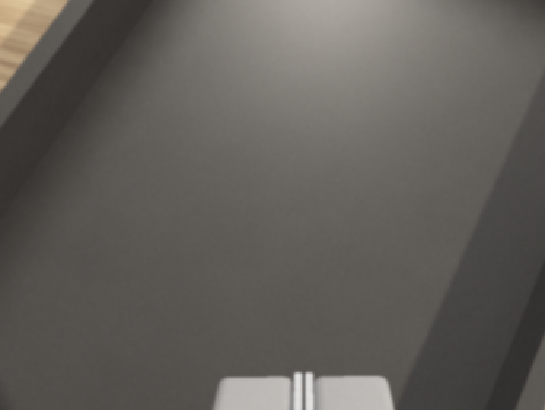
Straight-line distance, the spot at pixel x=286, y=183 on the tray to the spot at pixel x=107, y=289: 77 mm.
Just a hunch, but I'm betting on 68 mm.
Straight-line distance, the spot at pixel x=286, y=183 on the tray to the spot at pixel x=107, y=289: 77 mm.
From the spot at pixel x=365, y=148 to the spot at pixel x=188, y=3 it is 98 mm.
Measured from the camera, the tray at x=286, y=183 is 259 mm away.
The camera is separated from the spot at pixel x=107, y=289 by 248 mm.
